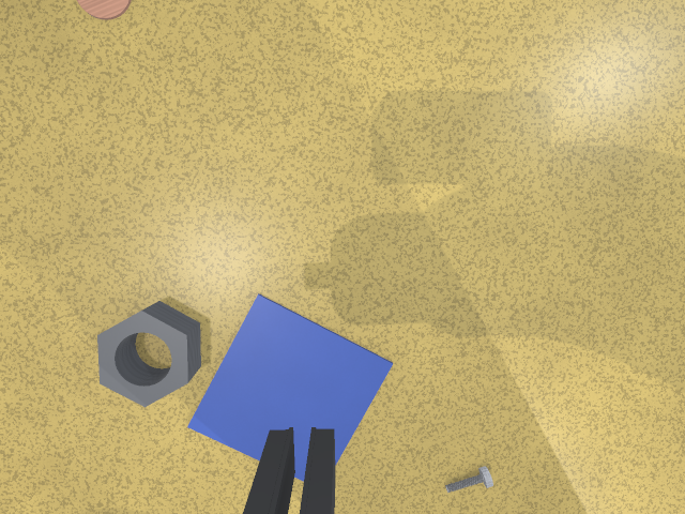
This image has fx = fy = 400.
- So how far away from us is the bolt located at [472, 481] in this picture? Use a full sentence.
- Relative to the camera, the bolt located at [472, 481] sits at a depth of 21cm.
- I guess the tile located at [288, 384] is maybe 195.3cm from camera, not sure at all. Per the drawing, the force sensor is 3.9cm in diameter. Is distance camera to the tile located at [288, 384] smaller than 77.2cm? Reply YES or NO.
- YES
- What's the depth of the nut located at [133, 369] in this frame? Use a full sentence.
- Seen from the camera, the nut located at [133, 369] lies at a depth of 18.8cm.
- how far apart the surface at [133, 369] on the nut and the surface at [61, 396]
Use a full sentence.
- The vector from the surface at [133, 369] on the nut to the surface at [61, 396] has a length of 4.5cm.
